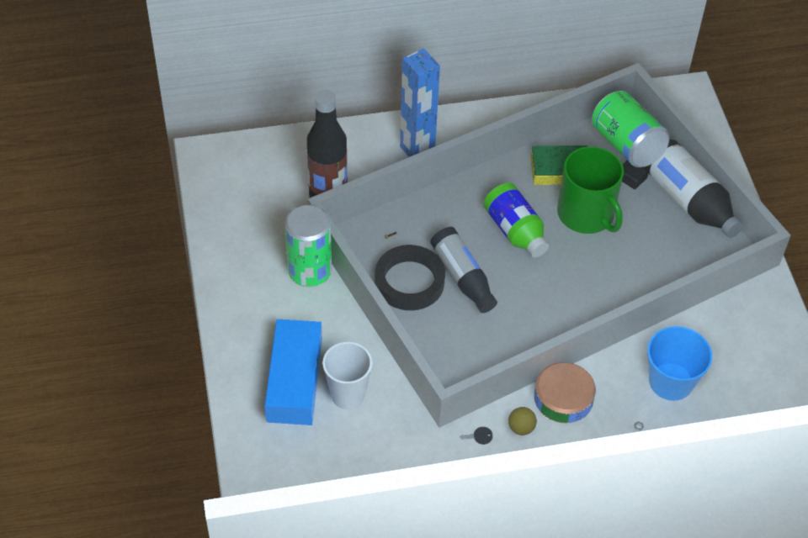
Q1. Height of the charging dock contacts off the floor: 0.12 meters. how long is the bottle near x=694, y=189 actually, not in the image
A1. 0.17 meters.

